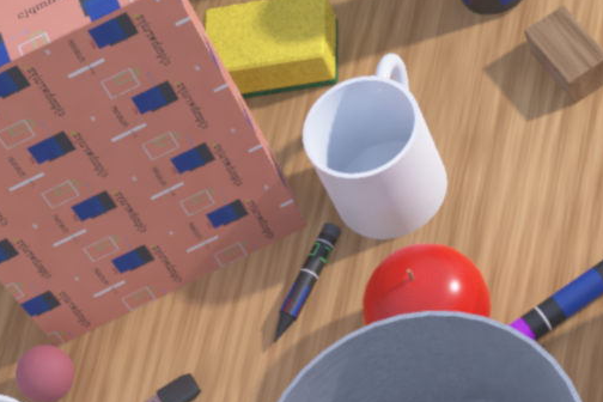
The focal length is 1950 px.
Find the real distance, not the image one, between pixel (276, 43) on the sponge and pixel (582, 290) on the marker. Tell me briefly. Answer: approx 301 millimeters
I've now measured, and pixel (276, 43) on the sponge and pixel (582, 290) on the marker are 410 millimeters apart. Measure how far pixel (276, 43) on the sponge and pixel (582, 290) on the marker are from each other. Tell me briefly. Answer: The stated value is 410 millimeters.
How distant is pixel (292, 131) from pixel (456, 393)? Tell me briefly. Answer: 353 millimeters
